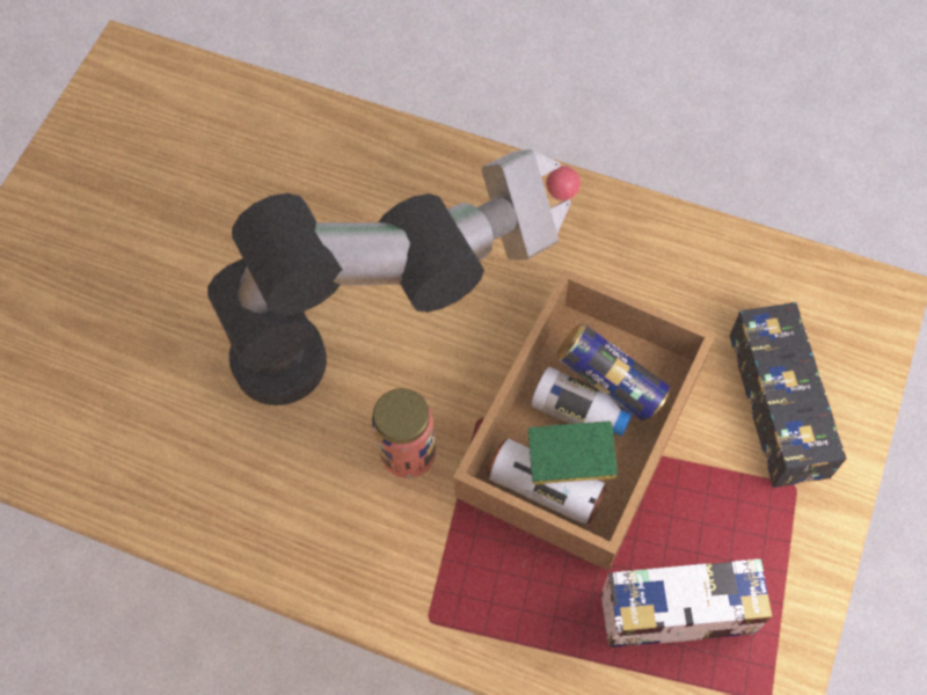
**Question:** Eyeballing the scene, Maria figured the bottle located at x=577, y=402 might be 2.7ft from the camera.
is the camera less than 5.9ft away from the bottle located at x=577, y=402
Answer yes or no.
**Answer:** yes

